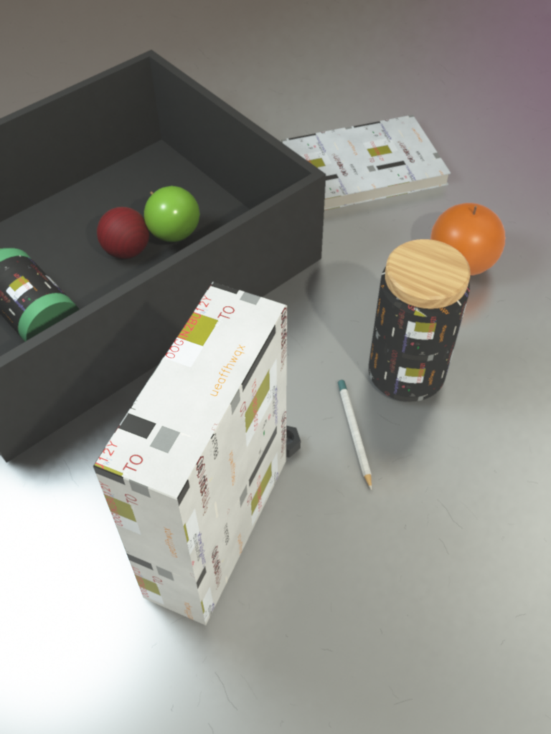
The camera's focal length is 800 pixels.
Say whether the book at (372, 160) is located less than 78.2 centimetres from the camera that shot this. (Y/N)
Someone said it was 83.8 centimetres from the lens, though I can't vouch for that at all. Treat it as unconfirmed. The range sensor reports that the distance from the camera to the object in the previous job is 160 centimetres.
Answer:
N
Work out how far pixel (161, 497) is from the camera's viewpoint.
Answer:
around 47.8 centimetres
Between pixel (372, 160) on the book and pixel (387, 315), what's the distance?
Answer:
around 34.3 centimetres
